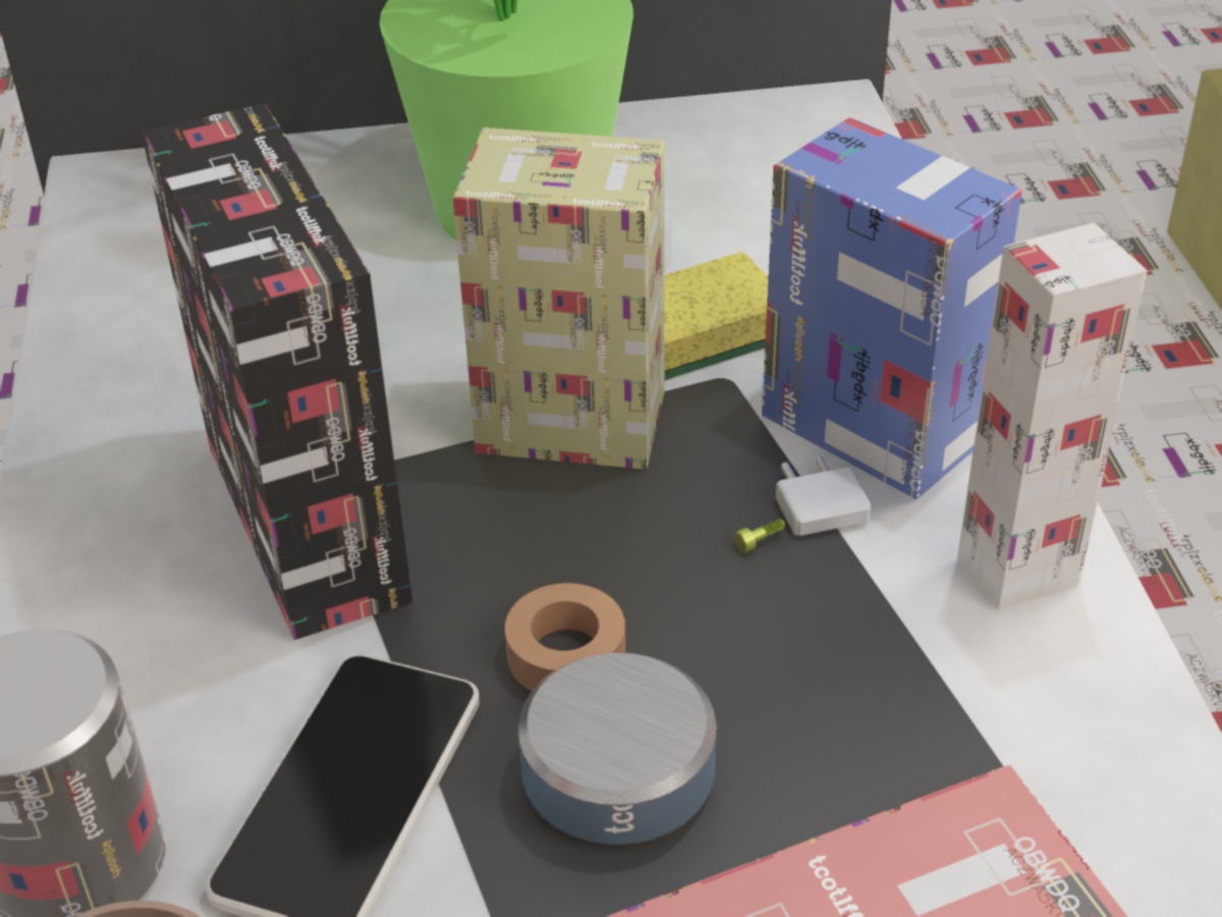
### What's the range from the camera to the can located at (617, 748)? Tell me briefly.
The depth of the can located at (617, 748) is 756mm.

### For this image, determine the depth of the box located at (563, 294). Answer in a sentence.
The distance from the camera to the box located at (563, 294) is 878mm.

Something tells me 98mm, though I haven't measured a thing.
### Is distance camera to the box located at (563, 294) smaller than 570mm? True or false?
False

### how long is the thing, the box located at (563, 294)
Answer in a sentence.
The true length of the box located at (563, 294), not its pixel size, is 172mm.

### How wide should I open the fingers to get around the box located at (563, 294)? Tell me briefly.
Width-wise, the box located at (563, 294) comes in at 106mm.

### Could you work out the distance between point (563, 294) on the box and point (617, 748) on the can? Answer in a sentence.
A string stretched from point (563, 294) on the box to point (617, 748) on the can would measure 237mm.

